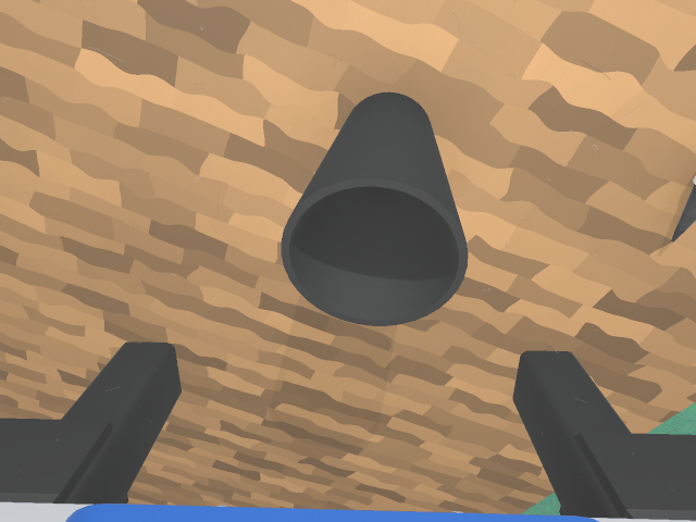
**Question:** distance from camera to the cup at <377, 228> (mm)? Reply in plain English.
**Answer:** 225 mm, roughly.

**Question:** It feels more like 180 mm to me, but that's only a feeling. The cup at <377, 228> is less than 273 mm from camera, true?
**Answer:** yep

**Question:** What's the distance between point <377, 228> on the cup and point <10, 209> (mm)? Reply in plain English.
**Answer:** The distance is about 252 mm.

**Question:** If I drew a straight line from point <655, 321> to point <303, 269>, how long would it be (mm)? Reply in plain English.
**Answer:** ~252 mm

